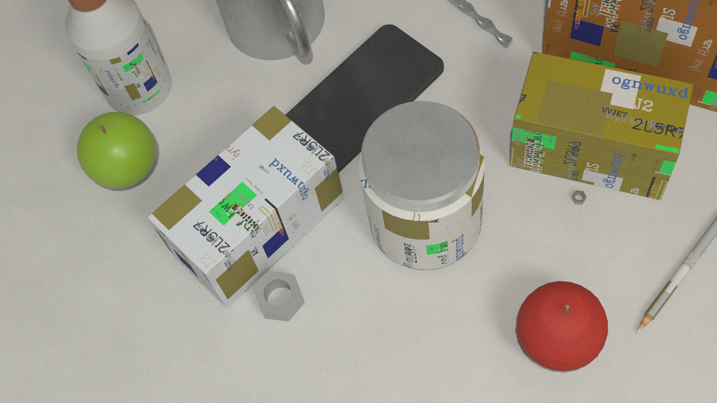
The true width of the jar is 0.083m.
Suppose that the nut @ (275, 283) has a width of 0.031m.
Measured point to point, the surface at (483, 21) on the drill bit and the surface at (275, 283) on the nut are 0.28m apart.
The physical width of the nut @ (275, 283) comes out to 0.031m.
